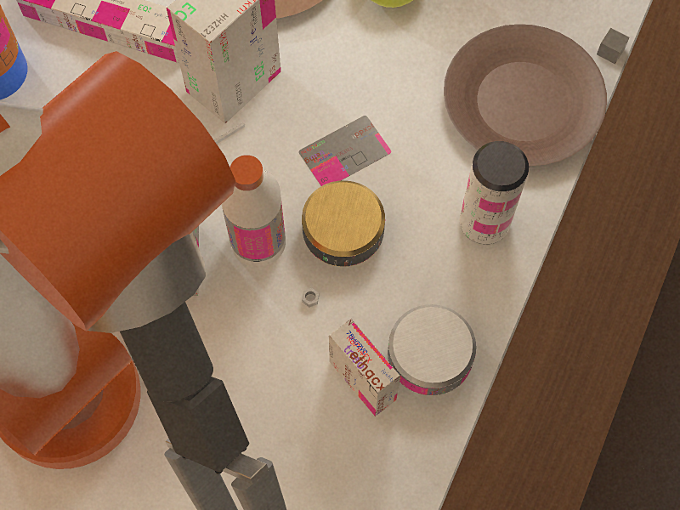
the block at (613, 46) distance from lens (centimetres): 124.6
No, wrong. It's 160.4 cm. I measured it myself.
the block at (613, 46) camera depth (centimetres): 160.4
